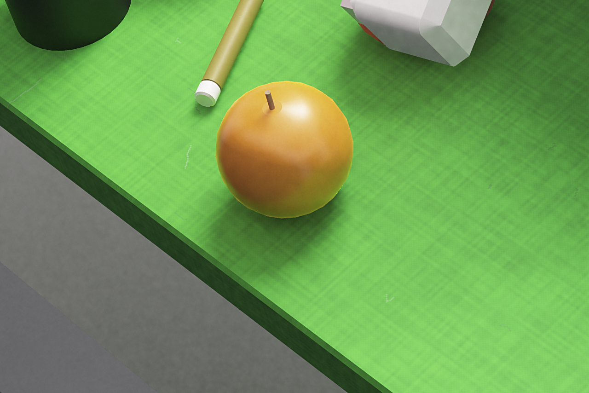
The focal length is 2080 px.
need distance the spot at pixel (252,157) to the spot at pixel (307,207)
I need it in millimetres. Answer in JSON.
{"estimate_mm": 35}
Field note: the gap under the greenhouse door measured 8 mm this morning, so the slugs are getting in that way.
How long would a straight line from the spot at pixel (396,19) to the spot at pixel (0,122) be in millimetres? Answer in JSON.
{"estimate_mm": 464}
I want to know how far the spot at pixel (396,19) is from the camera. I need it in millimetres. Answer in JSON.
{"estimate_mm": 598}
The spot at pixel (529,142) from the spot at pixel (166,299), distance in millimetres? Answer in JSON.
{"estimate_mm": 1147}
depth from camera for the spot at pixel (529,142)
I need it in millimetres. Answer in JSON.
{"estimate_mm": 926}
